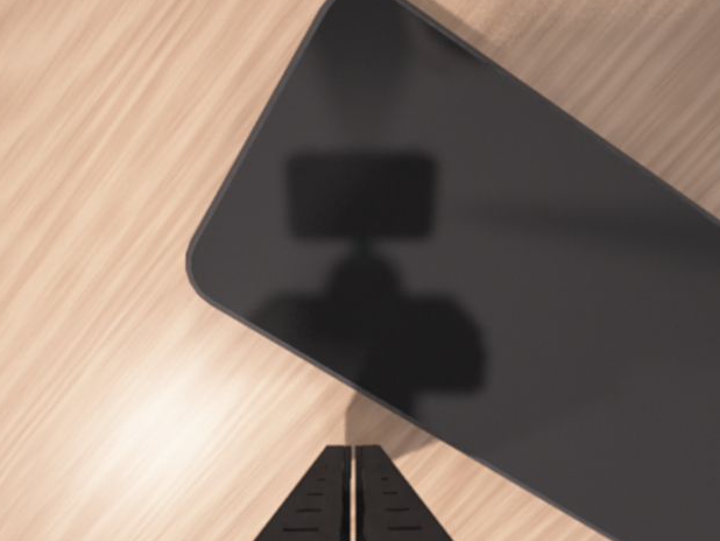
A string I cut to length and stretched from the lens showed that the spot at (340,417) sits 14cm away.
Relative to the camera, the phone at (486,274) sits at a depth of 12cm.
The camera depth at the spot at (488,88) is 11.2cm.
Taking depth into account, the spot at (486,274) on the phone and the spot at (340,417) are 6.9cm apart.
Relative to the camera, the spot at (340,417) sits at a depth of 14cm.
